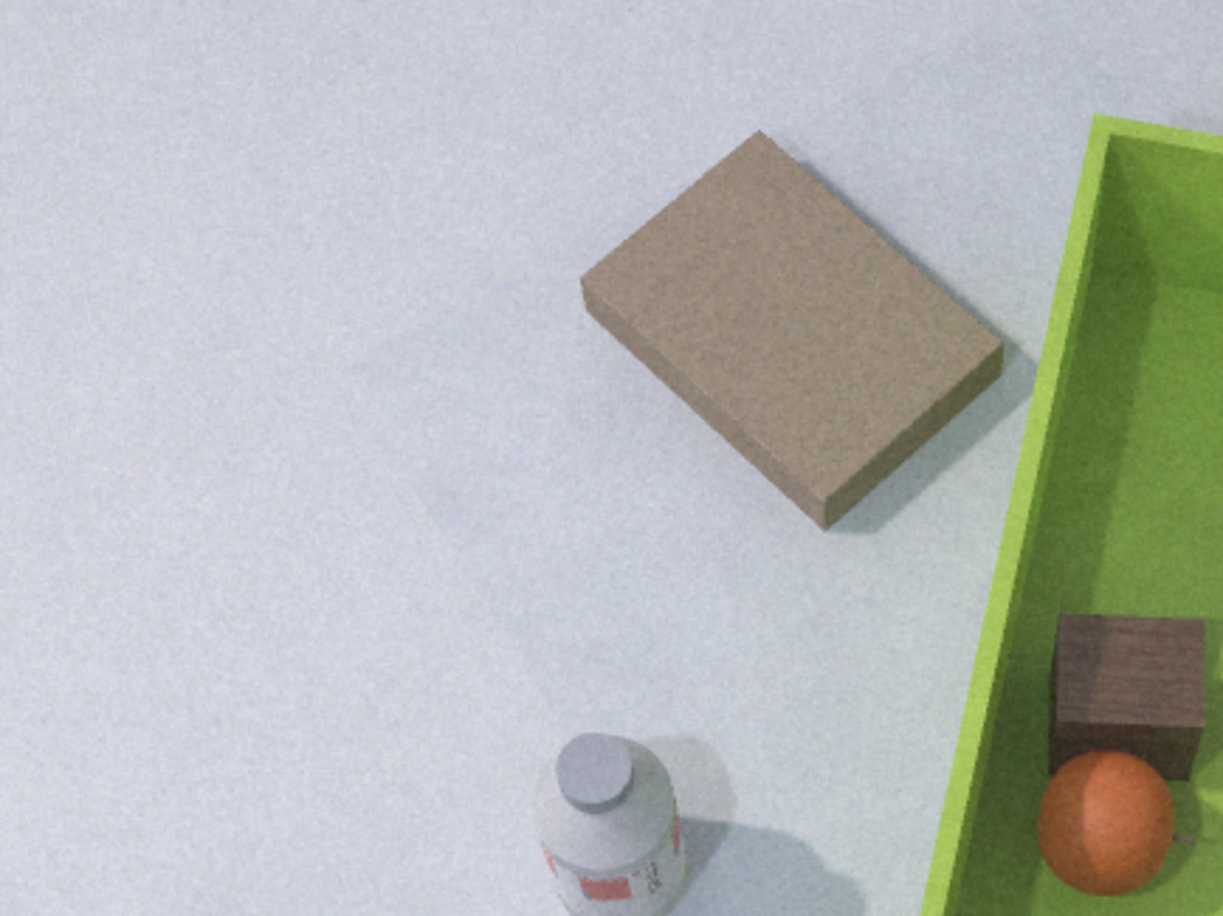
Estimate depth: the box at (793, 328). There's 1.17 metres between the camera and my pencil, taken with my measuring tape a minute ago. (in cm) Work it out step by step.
Physical span ~ 16.7 cm
Edge pixels: (665, 207), (922, 444)
Span in the image = sqrt((922 - 665)**2 + (444 - 207)**2) = 350 px
Focal length ~ 2790 px
Distance from the camera = focal length * physical span / span in the image = 2790 * 16.7 / 350 = 133.1 cm
